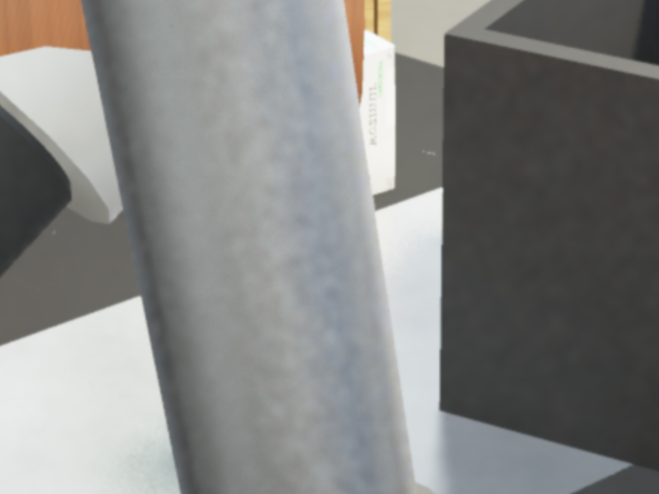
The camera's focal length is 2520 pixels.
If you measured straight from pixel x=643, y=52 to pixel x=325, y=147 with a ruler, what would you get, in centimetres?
53.6 cm

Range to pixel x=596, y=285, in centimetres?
98.8 cm

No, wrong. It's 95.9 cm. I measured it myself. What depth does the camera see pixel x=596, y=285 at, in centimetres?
95.9 cm

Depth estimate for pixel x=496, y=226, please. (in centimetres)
97.1 cm

